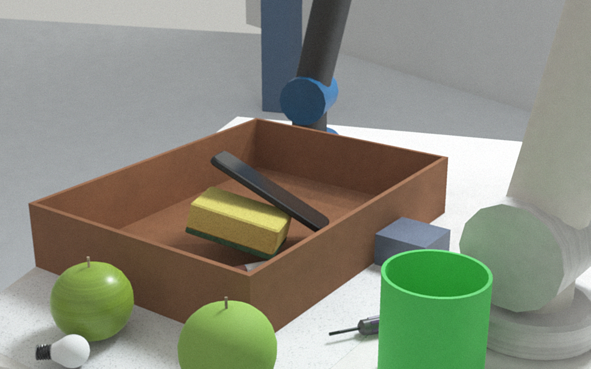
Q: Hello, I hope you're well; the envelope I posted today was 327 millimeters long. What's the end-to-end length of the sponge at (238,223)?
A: Around 111 millimeters.
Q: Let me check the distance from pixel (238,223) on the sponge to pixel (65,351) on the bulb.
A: Around 243 millimeters.
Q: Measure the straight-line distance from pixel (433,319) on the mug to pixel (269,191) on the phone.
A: Around 326 millimeters.
